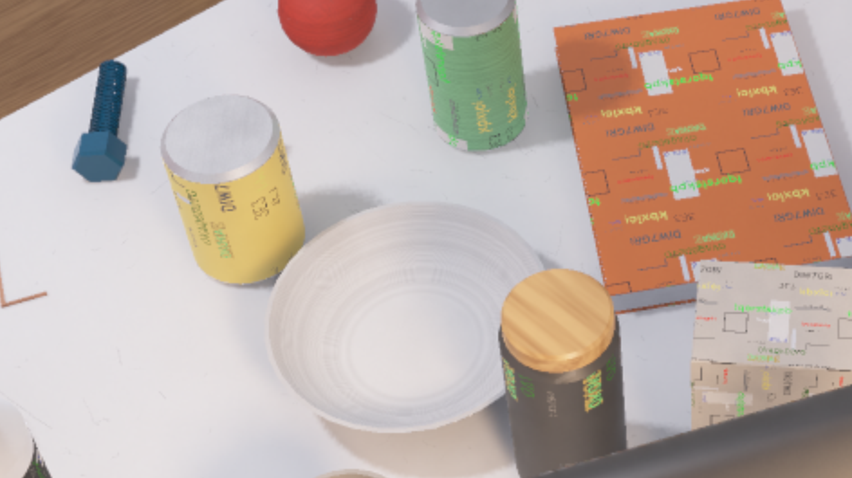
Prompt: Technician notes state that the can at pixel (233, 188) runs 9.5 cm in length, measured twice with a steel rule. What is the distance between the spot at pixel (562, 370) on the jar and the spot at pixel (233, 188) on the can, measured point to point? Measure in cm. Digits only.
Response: 20.8

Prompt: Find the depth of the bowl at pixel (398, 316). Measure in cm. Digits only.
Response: 93.1

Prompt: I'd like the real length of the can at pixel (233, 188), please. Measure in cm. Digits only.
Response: 9.5

